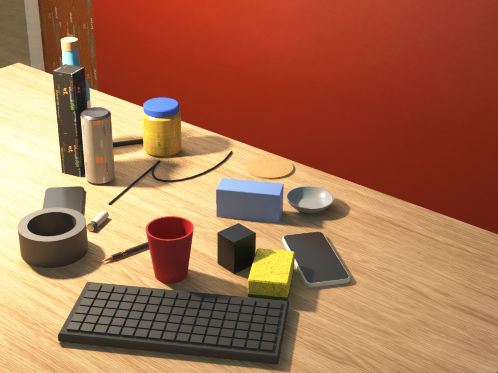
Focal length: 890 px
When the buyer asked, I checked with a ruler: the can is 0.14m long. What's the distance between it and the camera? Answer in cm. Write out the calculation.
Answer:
Real size = 14.0 cm (from the question)
Endpoints: (95, 107), (100, 184)
Size in the image = sqrt((100 - 95)**2 + (184 - 107)**2) = 77 px
Distance = focal length * real size / size in the image = 890 * 14.0 / 77 = 161.8 cm
